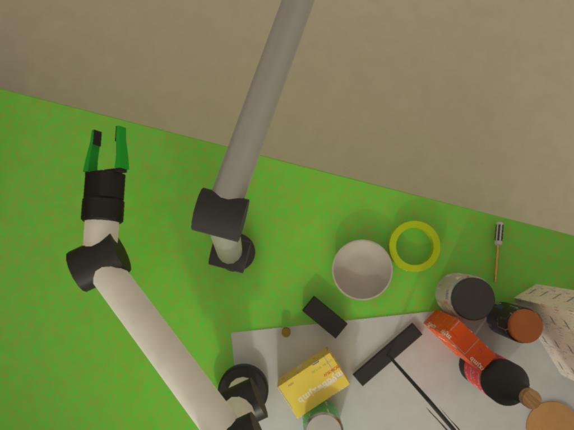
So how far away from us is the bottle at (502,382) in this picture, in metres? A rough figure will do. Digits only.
1.12
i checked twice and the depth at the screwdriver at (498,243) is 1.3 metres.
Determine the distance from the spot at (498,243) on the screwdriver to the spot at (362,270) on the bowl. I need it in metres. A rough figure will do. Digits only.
0.27
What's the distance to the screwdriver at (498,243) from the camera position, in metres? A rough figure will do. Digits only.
1.3
